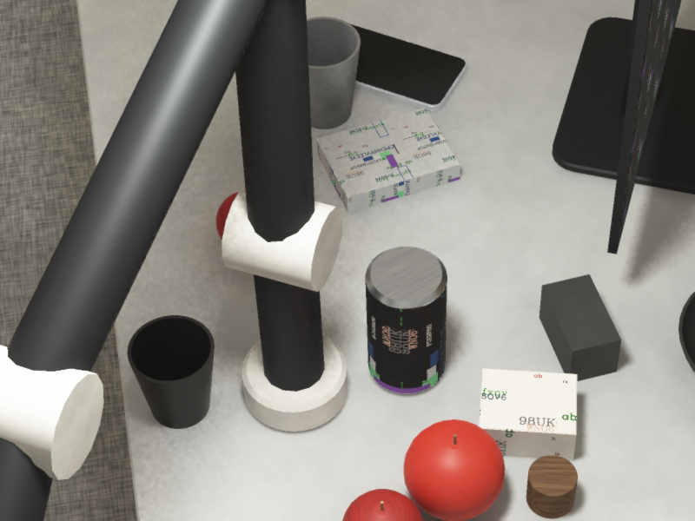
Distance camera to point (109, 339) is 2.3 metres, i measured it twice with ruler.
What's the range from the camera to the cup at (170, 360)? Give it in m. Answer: 1.4 metres
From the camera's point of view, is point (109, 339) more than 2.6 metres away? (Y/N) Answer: N
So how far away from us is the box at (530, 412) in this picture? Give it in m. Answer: 1.4 metres
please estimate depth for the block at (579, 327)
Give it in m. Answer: 1.4 metres
